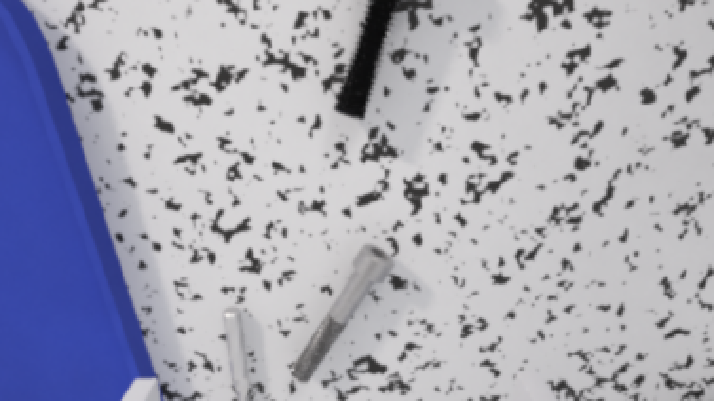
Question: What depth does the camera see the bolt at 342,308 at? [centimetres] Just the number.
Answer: 16.7

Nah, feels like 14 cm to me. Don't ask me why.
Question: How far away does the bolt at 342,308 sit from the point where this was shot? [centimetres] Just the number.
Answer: 16.7

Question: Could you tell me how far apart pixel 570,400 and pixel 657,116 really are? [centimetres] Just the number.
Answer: 10.8

